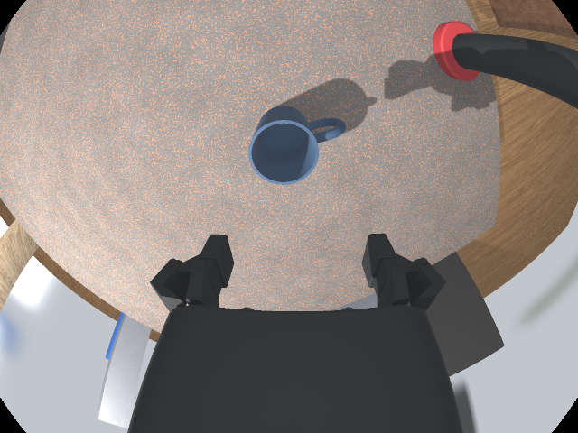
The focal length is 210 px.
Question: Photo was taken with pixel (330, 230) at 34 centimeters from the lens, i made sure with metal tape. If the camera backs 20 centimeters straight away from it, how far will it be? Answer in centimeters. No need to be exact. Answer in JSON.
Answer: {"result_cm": 54}

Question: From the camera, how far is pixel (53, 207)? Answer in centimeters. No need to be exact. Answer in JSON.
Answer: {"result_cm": 28}

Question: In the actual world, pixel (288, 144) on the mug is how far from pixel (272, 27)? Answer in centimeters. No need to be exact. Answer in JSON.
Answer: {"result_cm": 14}

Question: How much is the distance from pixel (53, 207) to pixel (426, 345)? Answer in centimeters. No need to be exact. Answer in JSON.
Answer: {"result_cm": 66}

